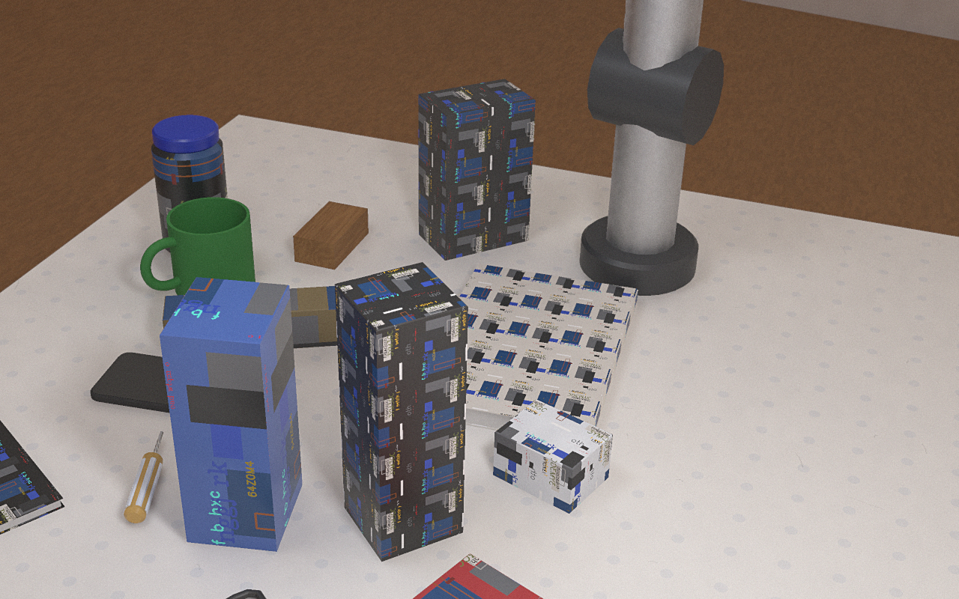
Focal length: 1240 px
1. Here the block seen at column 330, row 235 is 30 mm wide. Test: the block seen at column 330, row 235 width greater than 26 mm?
yep
